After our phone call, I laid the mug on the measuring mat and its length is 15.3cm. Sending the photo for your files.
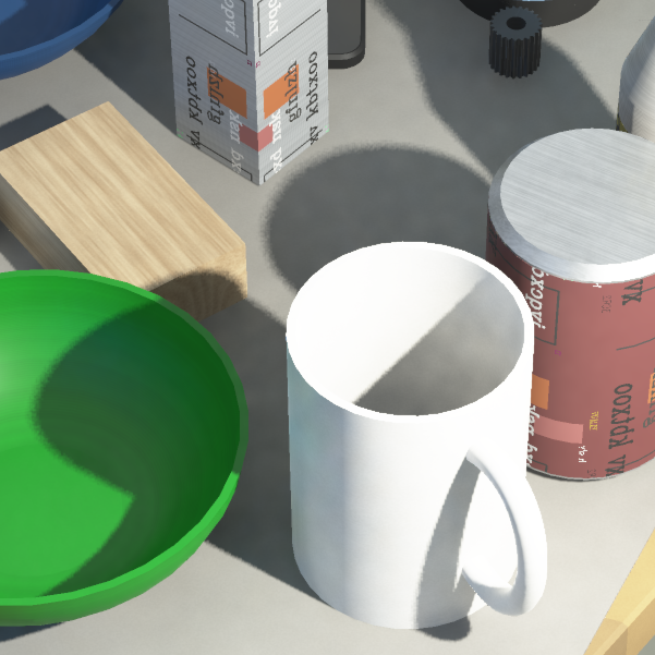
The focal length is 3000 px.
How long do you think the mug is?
It's 15.3cm long.
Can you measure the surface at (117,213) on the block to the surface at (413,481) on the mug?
It comes to 24.2cm.
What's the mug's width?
9.1cm wide.
